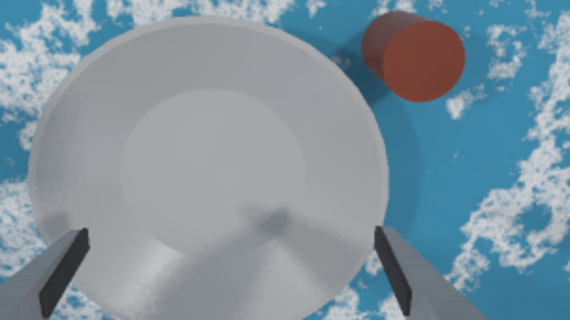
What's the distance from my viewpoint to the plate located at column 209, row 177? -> 21.8 centimeters
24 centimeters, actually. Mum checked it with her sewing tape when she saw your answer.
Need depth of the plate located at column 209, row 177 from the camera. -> 24 centimeters
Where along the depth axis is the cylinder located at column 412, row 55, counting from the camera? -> 19 centimeters
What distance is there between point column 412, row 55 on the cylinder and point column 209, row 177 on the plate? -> 11.1 centimeters
